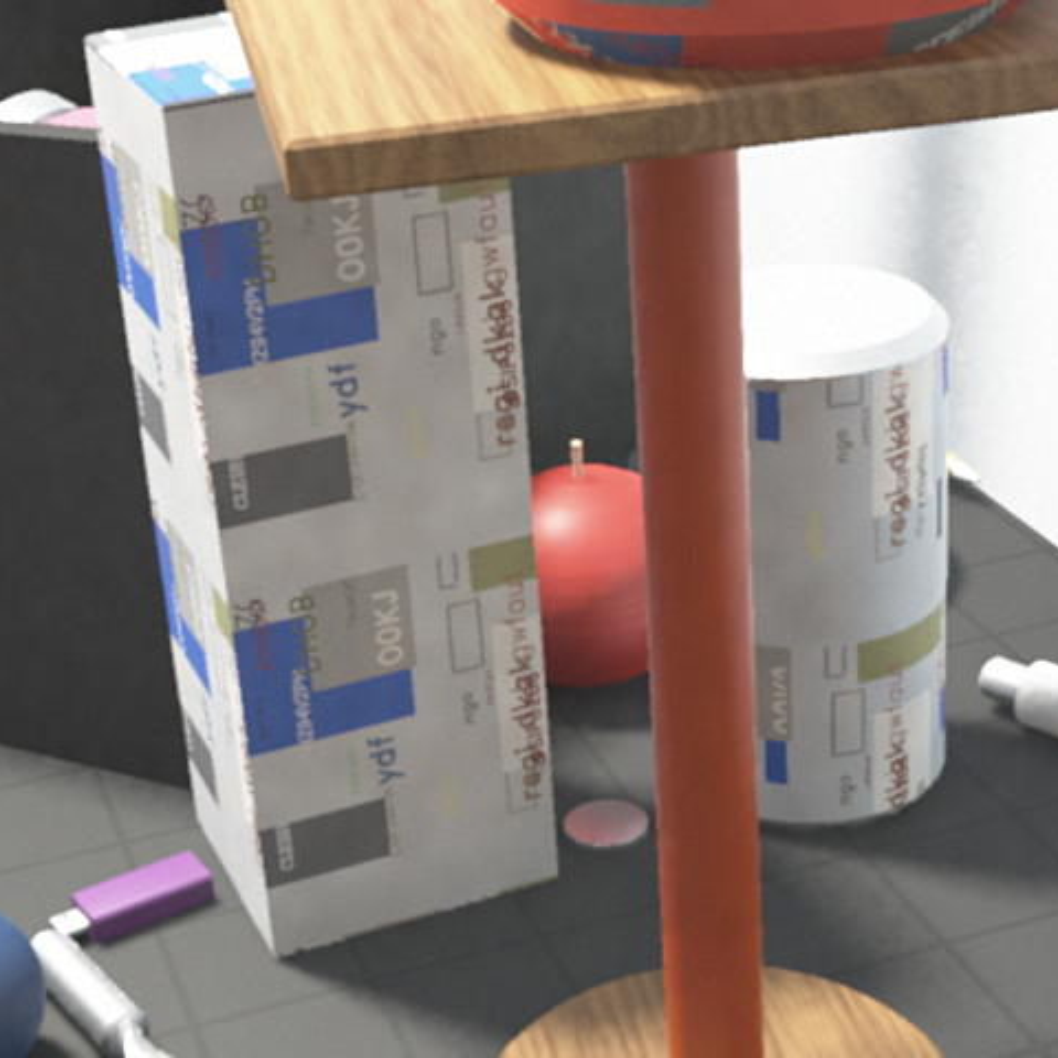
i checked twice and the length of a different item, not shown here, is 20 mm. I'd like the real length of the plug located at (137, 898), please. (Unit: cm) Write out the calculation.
Distance ~ 55.4 cm
Opposite edges: (56, 929), (207, 872)
Apparent size = sqrt((207 - 56)**2 + (929 - 872)**2) = 161 px
Focal length ~ 2400 px
Physical size = distance * apparent size / focal length = 55.4 * 161 / 2400 = 3.7 cm
